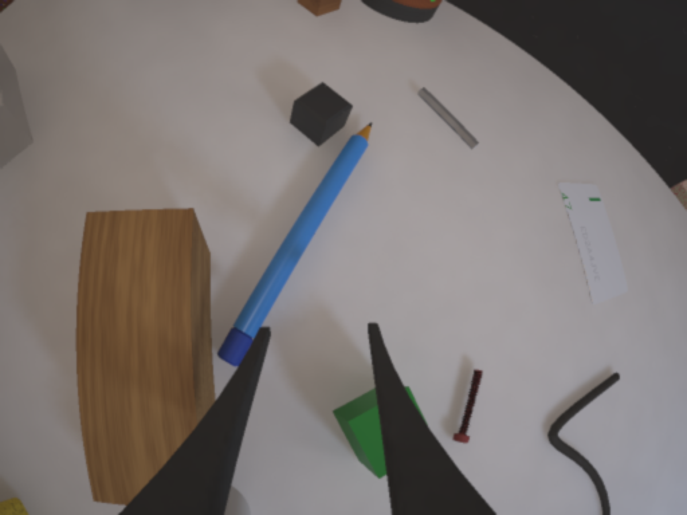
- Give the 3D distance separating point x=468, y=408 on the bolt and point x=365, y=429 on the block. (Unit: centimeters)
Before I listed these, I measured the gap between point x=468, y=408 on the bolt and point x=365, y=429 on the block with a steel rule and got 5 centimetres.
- 5 centimetres
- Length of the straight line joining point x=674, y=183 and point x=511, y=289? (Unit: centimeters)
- 57 centimetres
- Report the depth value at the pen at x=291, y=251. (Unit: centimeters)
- 12 centimetres
